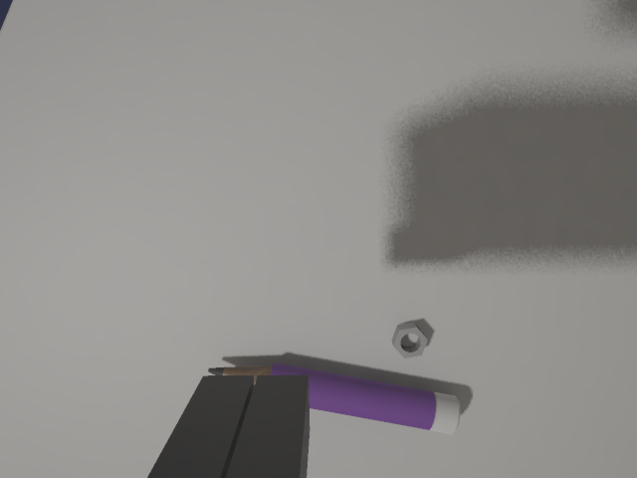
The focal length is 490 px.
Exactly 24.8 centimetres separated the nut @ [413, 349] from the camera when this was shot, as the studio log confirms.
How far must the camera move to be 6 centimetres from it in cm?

18.8

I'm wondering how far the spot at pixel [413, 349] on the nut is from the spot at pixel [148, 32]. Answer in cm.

20

